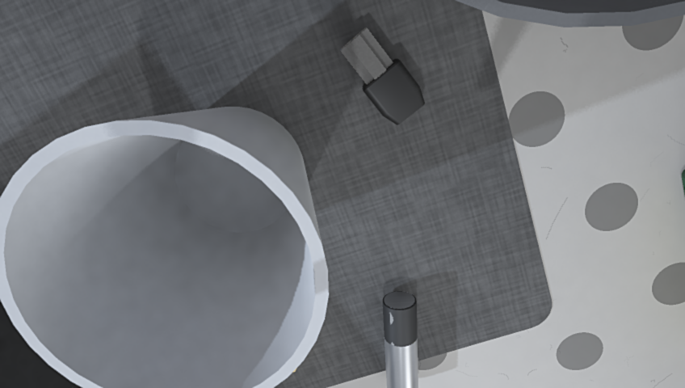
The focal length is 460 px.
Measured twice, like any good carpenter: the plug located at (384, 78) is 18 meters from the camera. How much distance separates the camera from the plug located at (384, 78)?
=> Roughly 0.158 meters. The 18 meters figure must have the wrong number or unit.
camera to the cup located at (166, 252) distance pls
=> 0.16 meters
